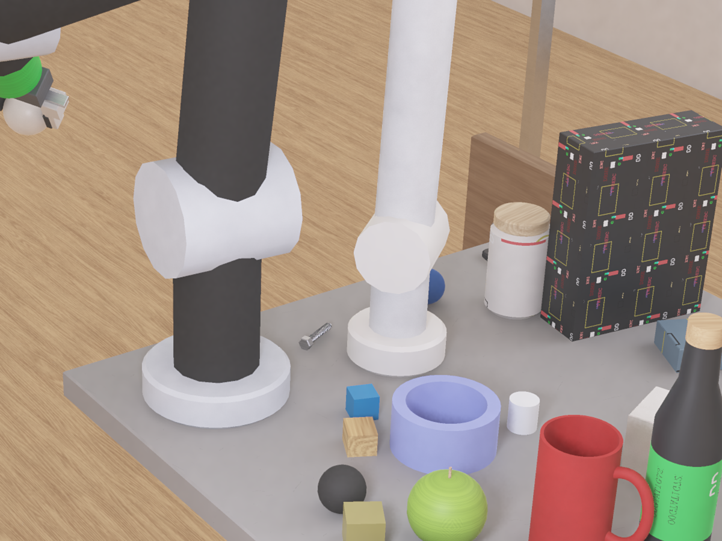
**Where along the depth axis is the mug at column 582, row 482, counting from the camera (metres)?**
Approximately 1.32 m.

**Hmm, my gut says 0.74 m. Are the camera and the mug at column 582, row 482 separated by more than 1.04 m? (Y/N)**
Y.

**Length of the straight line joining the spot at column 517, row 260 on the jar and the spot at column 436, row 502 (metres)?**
Approximately 0.44 m.

